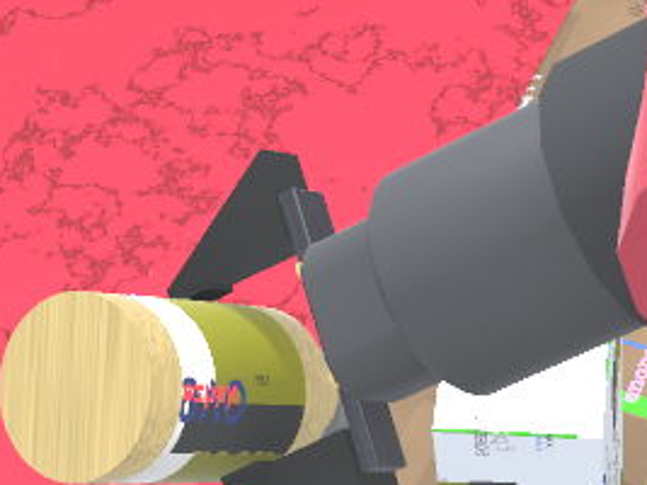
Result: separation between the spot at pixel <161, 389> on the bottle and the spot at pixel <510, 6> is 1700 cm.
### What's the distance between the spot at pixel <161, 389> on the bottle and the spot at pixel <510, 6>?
Roughly 1717 mm. The 1700 cm figure must have the wrong number or unit.

